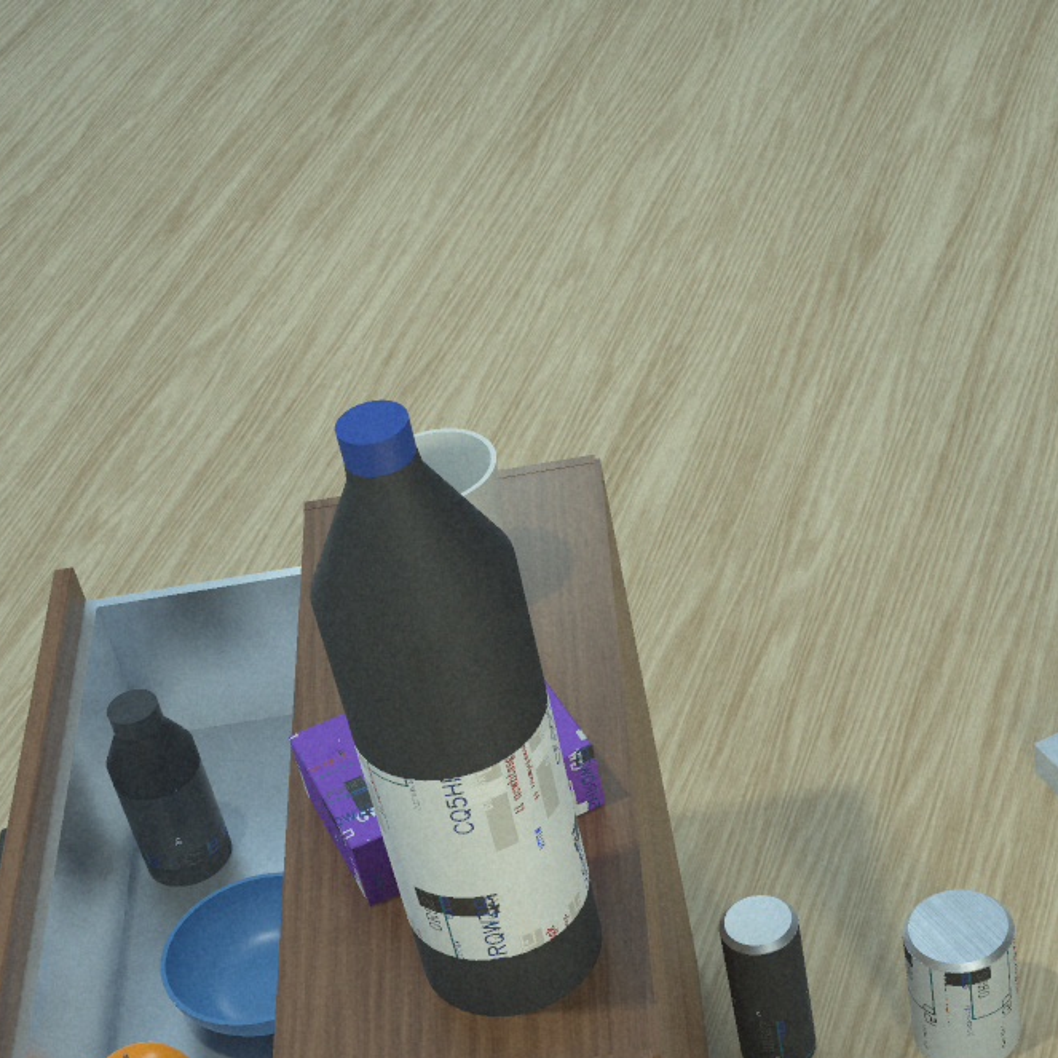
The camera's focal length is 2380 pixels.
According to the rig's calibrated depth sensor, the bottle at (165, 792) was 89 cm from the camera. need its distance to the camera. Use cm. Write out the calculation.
Distance = 89.0 cm (from the question)
No estimate is needed, so the answer is 89.0 cm.
